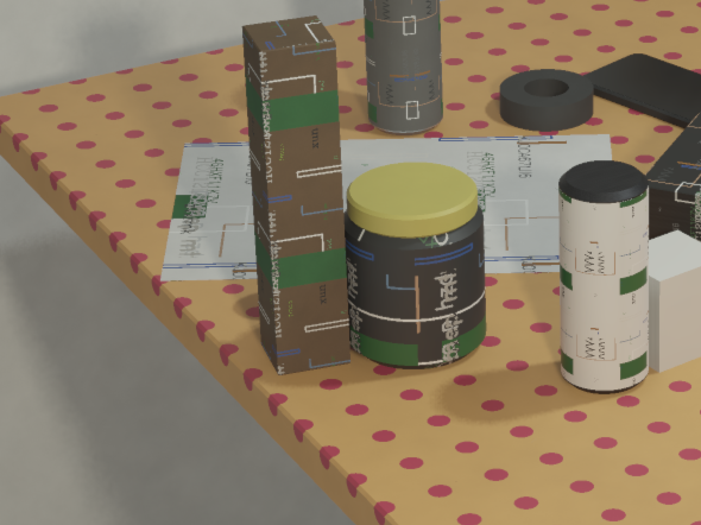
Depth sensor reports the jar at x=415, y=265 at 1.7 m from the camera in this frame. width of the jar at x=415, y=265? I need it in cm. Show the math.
Depth = 170.0 cm (from the question)
Edge pixels: (346, 268), (483, 262)
Span in the image = sqrt((483 - 346)^2 + (268 - 262)^2) = 137 px
Focal length ≈ 3260 px
Real span = depth * span in the image / focal length = 170.0 * 137 / 3260 = 7.1 cm
